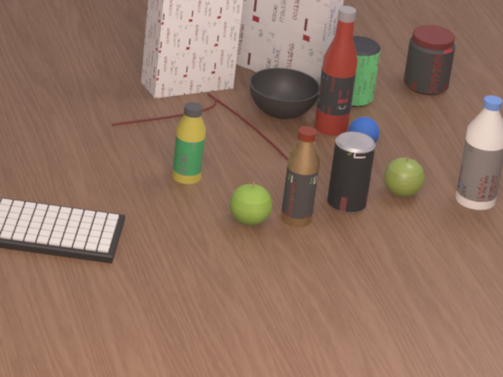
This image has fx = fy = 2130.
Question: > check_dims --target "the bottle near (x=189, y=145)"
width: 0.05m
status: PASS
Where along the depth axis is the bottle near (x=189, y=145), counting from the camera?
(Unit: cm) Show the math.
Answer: True size ~ 5.0 cm (as stated)
Opposite edges: (175, 141), (203, 144)
Size in pixels = sqrt((203 - 175)**2 + (144 - 141)**2) = 28 px
Distance = focal length * true size / size in pixels = 2130 * 5.0 / 28 = 380.4 cm
